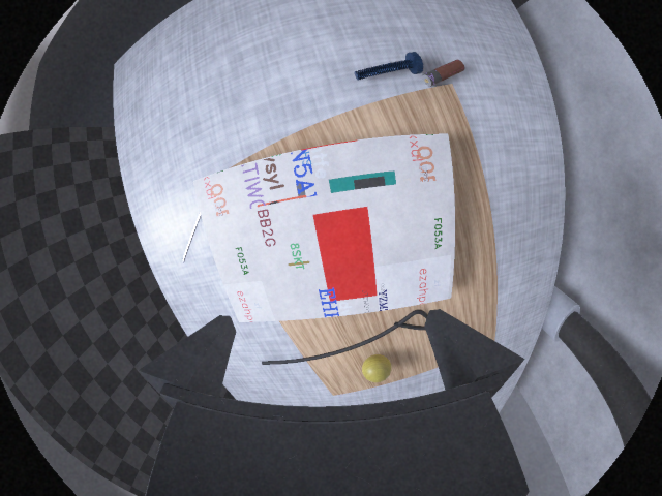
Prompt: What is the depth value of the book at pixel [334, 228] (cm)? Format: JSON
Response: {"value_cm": 19.4}

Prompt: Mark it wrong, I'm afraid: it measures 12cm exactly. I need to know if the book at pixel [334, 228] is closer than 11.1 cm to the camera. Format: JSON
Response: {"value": false}

